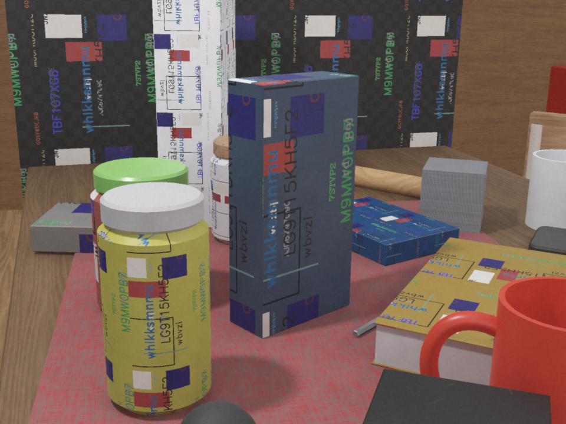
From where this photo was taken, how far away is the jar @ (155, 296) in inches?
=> Approx. 15.6 inches
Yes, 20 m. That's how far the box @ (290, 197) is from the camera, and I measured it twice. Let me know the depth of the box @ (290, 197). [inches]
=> I think there's been a mix-up: it looks like 19.9 inches, not 20 m.
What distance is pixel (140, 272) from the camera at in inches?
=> Approx. 15.4 inches
